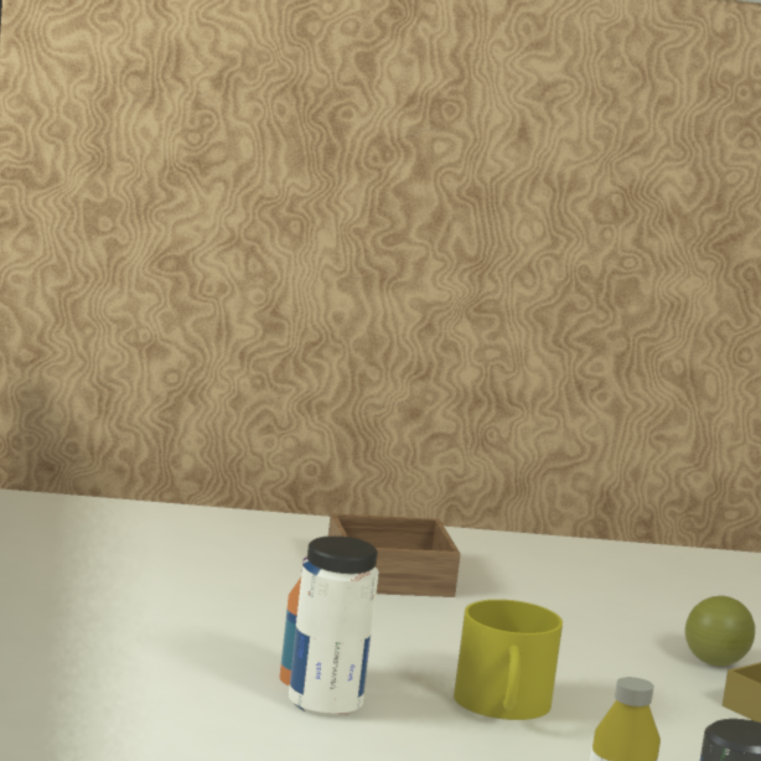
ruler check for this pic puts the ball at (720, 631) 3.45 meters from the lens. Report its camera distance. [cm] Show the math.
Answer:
Depth ~ 345.0 cm (your figure)
So the depth is 345.0 cm.
